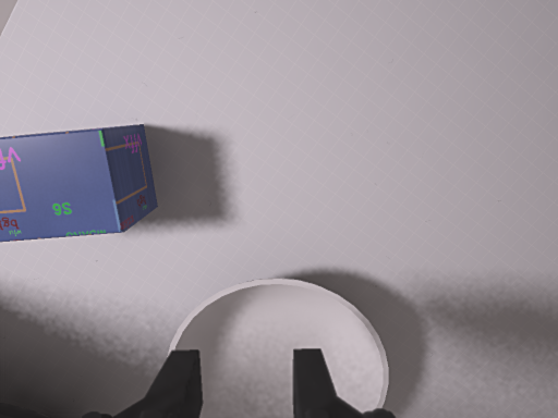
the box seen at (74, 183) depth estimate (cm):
16.9
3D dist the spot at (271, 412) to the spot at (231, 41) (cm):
22.2
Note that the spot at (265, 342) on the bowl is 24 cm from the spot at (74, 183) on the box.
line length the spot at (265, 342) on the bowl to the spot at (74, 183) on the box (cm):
24
